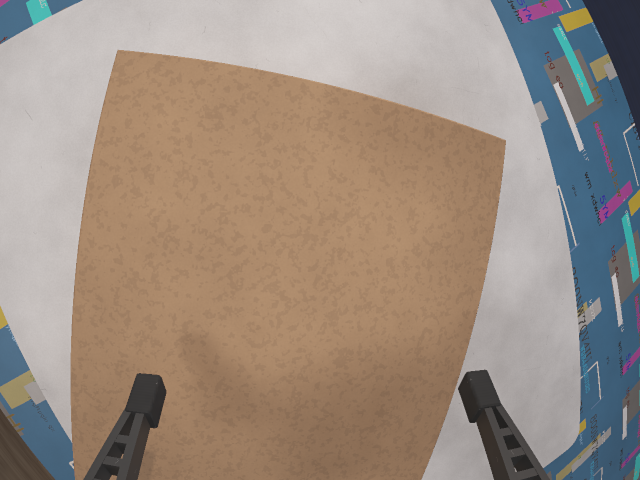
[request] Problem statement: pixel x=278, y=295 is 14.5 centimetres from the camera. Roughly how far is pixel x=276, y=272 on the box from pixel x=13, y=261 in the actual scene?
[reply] 14.5 centimetres
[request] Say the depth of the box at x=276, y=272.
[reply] 14.4 centimetres
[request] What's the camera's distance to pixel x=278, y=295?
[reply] 14.5 centimetres
